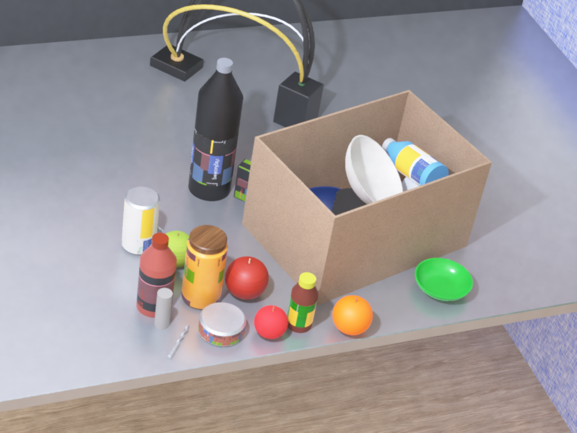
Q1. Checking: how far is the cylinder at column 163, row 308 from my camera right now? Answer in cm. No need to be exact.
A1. Roughly 232 cm from the viewpoint.

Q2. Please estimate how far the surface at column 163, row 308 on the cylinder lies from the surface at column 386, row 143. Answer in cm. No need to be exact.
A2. Approximately 60 cm.

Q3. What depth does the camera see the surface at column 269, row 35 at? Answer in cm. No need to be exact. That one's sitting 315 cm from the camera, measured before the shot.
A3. That's given as 315 cm.

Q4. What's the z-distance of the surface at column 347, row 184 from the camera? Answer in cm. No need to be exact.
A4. The camera is 273 cm from the surface at column 347, row 184.

